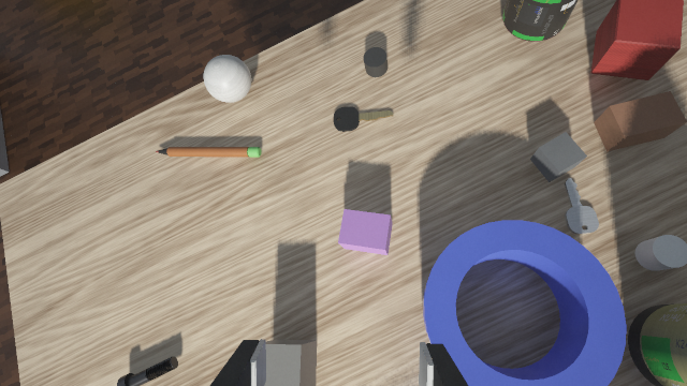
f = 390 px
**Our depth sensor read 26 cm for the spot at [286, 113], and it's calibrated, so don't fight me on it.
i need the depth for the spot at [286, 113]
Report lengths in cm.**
26 cm

